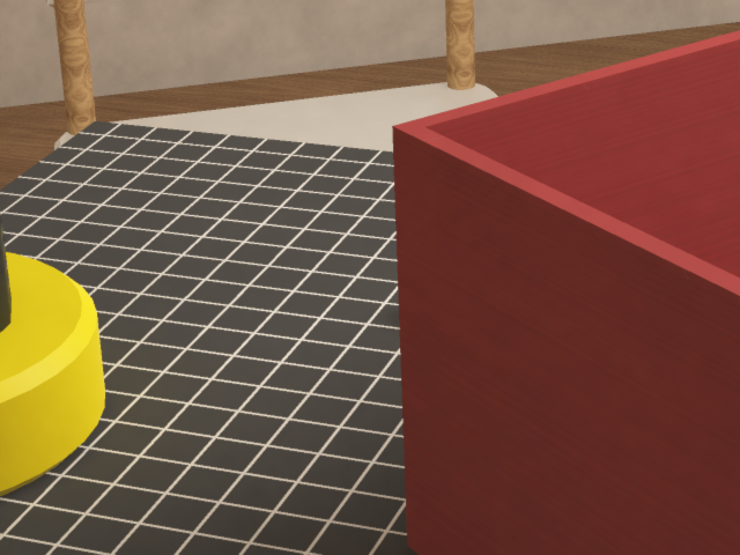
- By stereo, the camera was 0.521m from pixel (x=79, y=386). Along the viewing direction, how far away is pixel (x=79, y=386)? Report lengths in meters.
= 0.521
